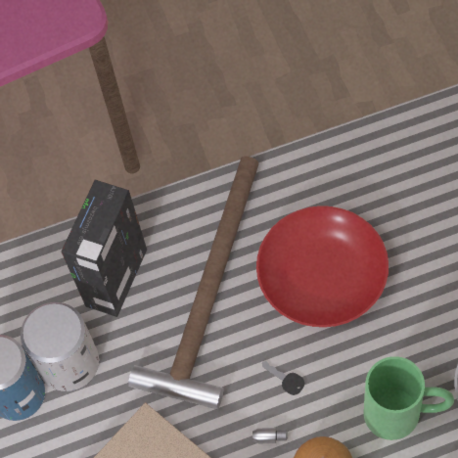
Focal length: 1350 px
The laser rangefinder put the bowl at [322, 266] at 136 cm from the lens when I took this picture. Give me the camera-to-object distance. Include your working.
Distance ≈ 136.0 cm (given)
Answer: 136.0 cm
